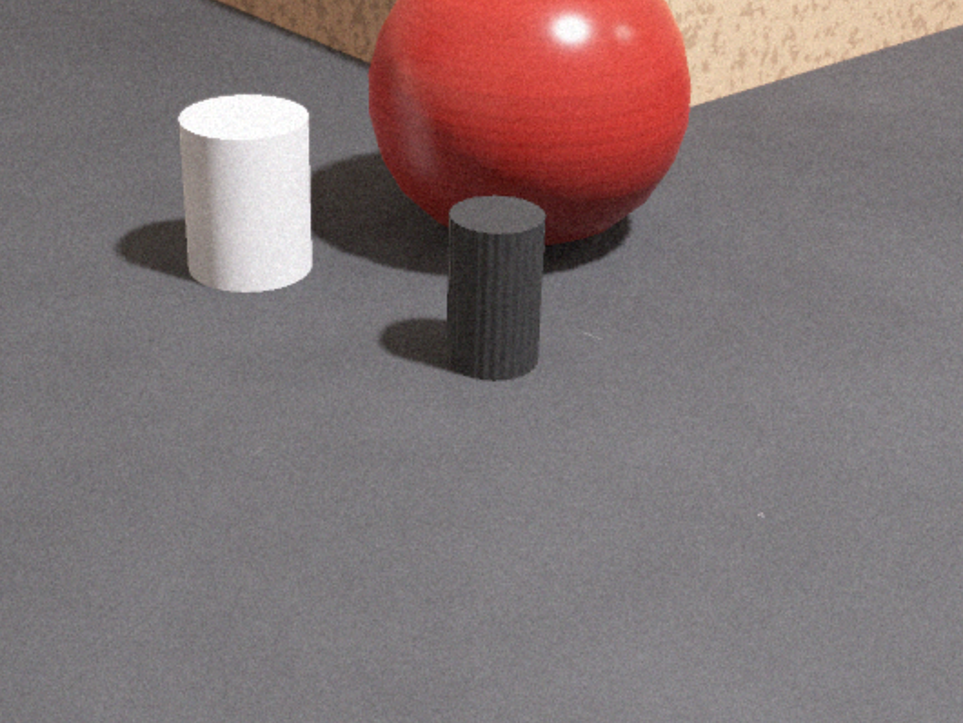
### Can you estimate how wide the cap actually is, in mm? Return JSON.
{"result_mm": 17}

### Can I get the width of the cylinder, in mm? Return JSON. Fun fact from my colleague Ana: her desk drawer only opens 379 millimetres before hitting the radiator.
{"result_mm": 26}

